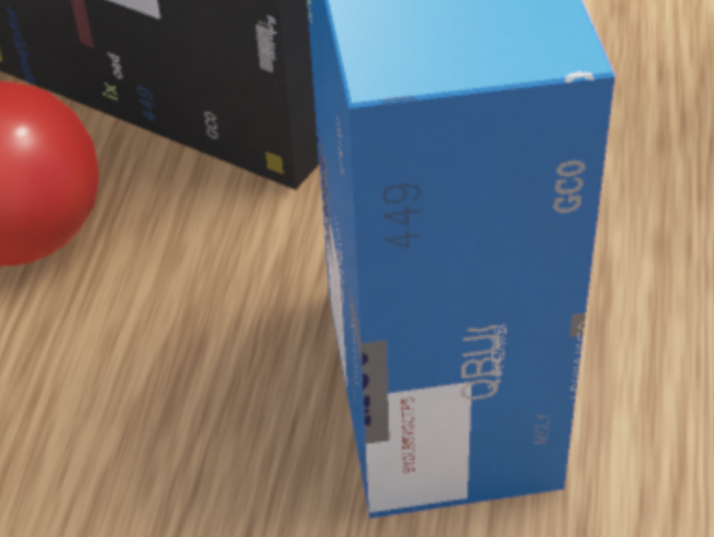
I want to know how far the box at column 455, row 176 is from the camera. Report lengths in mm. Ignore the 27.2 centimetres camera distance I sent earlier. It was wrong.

330 millimetres

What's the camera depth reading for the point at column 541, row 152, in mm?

328 millimetres

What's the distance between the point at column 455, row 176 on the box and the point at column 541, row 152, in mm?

21 millimetres

